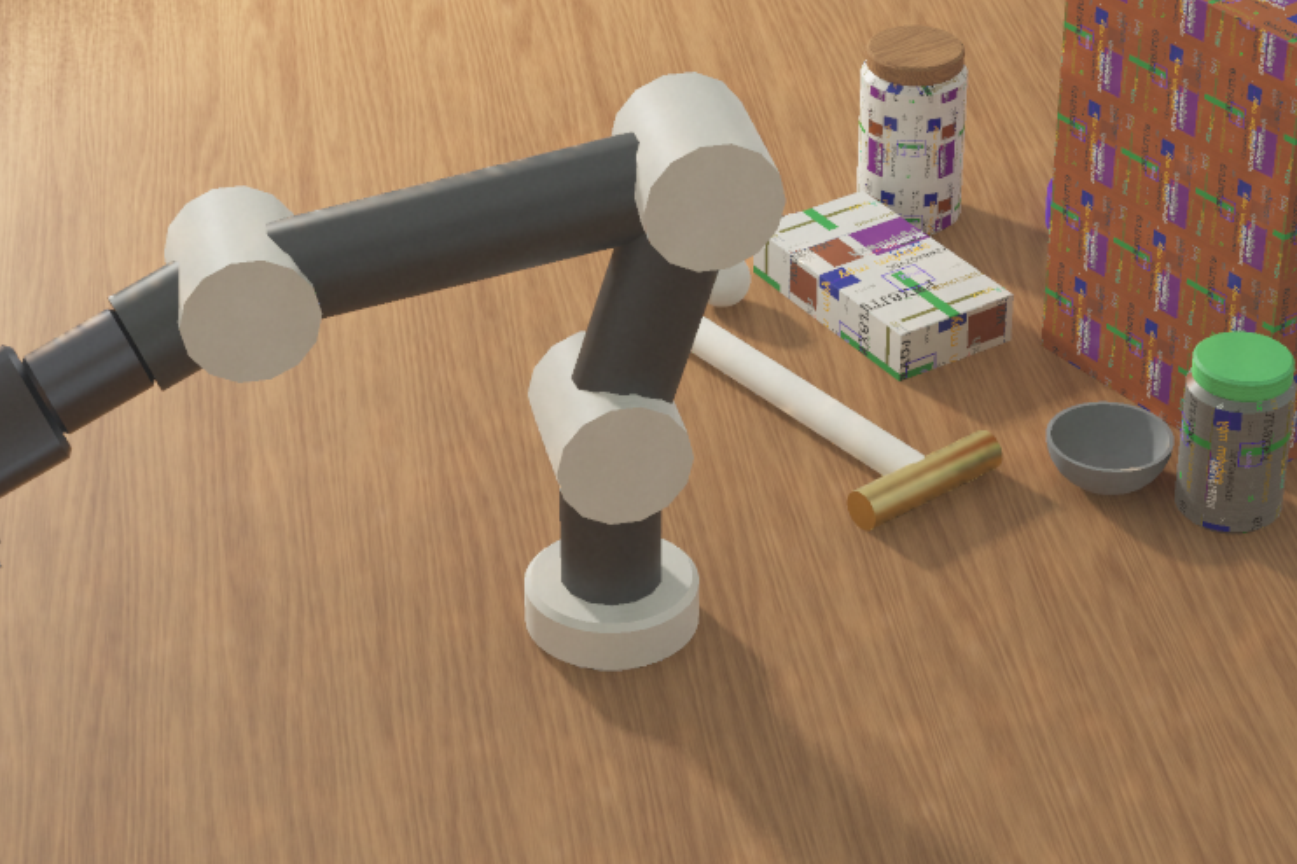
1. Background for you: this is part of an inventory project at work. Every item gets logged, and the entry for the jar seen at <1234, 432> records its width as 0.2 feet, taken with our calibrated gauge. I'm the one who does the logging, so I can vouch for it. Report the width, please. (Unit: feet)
0.2 feet.
